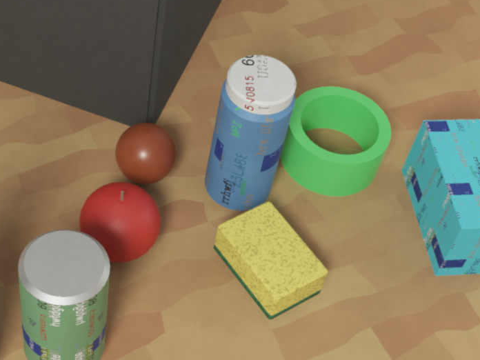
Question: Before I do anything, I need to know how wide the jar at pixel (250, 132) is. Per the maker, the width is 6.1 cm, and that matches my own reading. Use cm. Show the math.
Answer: True span = 6.1 cm, as given
No estimate is needed, so the answer is 6.1 cm.
